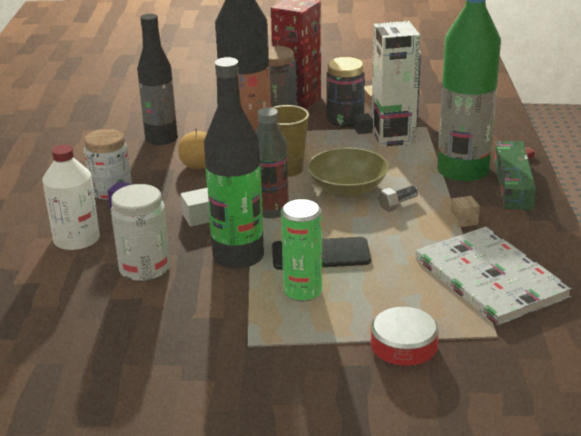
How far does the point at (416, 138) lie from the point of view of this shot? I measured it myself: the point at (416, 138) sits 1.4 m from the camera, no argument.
1.4 m

